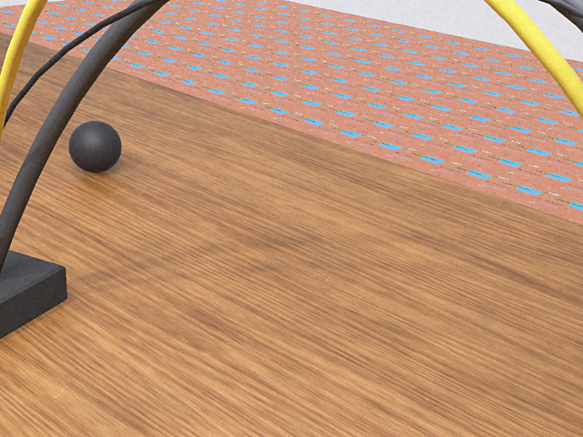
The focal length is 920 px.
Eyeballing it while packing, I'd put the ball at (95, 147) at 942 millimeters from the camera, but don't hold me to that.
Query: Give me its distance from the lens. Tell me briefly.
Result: The camera depth at the ball at (95, 147) is 874 millimeters.
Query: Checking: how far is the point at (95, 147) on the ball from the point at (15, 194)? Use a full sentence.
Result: Taking depth into account, the point at (95, 147) on the ball and the point at (15, 194) are 276 millimeters apart.
